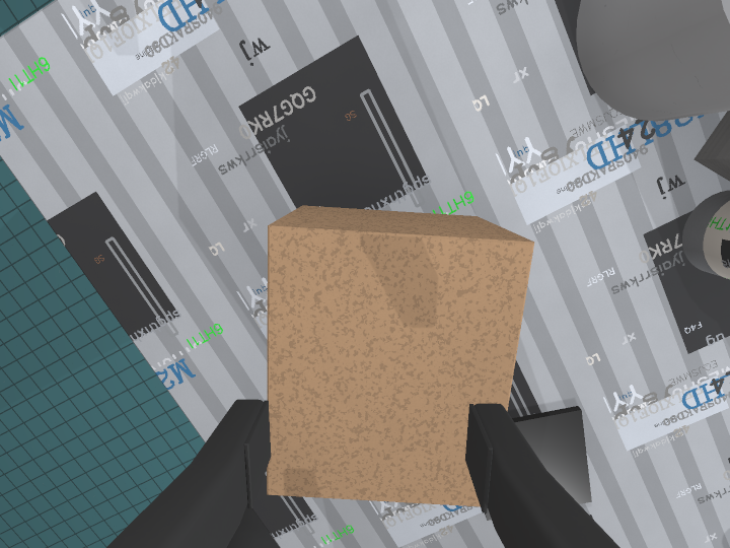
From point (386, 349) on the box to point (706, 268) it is 188 millimetres.
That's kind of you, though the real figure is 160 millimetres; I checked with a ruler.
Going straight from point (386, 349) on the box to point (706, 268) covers 160 millimetres.
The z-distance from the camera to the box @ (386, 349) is 135 millimetres.
